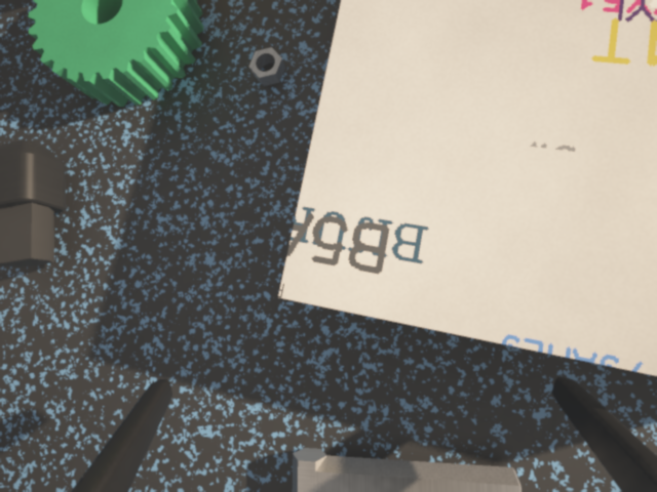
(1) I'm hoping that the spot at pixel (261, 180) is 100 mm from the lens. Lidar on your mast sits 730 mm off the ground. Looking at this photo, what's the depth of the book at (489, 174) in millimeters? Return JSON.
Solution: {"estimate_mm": 73}
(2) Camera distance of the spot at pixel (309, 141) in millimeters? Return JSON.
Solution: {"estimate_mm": 116}
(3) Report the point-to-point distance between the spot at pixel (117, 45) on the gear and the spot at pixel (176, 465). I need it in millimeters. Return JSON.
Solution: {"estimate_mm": 131}
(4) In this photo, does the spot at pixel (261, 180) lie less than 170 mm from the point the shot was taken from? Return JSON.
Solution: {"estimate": true}
